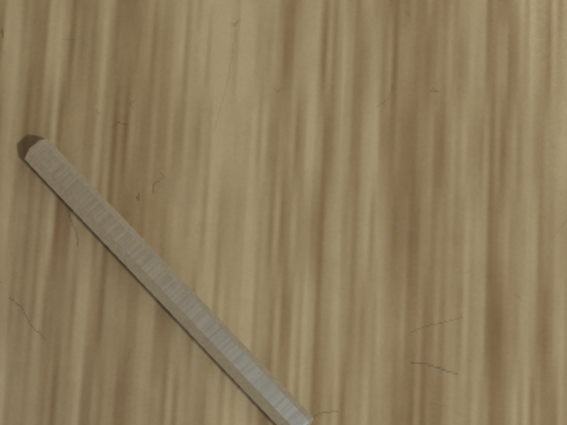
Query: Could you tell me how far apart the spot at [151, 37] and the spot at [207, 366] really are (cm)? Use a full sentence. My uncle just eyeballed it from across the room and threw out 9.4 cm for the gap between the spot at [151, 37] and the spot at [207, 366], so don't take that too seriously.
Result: The distance from the spot at [151, 37] to the spot at [207, 366] is 6.8 cm.
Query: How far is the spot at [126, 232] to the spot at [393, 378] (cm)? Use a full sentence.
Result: Measured point to point, the spot at [126, 232] and the spot at [393, 378] are 5.8 cm apart.
